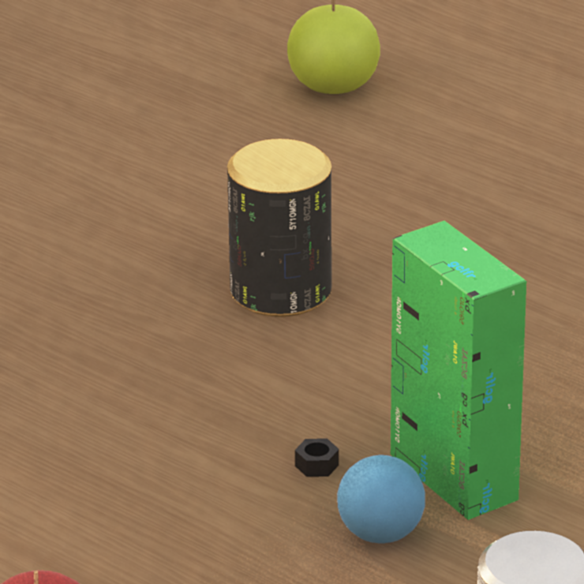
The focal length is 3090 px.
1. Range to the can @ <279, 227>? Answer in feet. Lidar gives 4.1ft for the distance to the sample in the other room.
7.2ft
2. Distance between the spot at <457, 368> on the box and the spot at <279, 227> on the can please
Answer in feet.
0.9ft
